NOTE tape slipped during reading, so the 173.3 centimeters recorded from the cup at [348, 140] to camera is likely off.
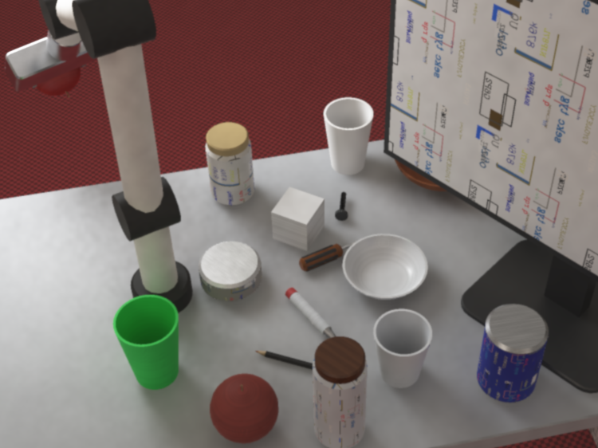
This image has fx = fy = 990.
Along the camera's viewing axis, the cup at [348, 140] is 144.6 centimeters out.
